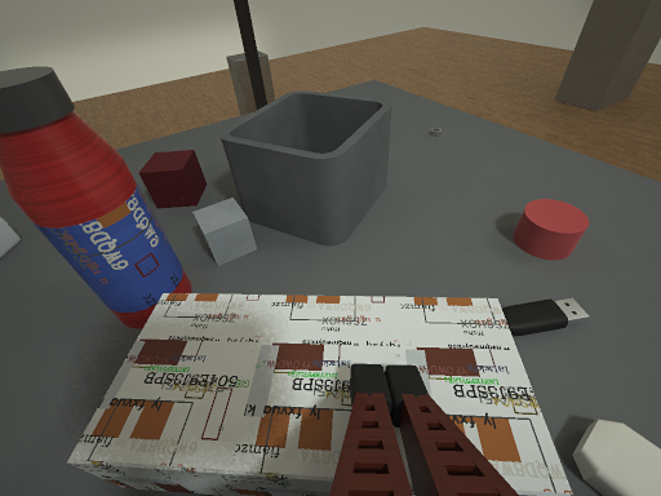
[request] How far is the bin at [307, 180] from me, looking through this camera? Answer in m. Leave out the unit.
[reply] 0.187
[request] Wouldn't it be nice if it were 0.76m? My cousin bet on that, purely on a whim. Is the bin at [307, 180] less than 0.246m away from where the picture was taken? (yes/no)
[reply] Yes.
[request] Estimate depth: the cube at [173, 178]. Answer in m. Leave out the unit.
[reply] 0.246
